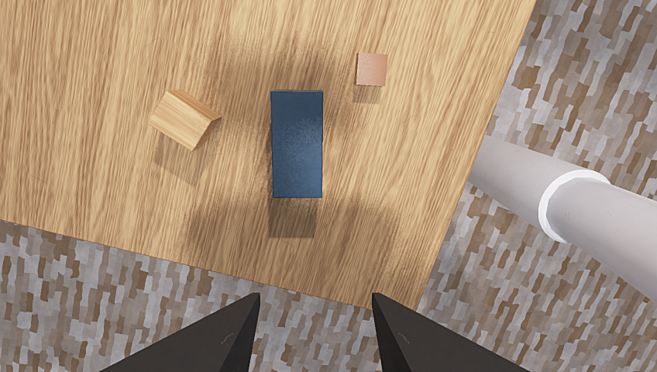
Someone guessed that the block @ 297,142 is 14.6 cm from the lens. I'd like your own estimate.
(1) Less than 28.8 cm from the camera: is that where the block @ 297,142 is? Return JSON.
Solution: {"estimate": false}
